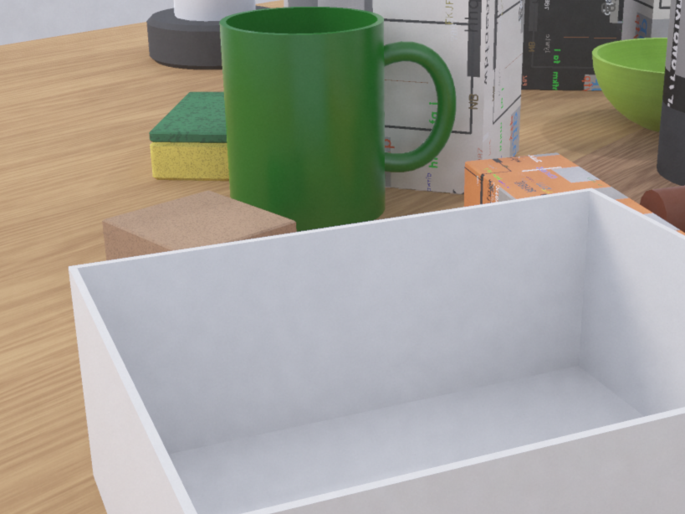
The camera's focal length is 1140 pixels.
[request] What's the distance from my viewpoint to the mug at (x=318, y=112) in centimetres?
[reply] 53.6 cm.
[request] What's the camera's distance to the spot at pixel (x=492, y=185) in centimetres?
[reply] 50.1 cm.
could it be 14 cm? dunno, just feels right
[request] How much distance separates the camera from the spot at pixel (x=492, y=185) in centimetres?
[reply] 50.1 cm.
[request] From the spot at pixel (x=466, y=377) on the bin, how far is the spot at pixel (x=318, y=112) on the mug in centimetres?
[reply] 18.6 cm.
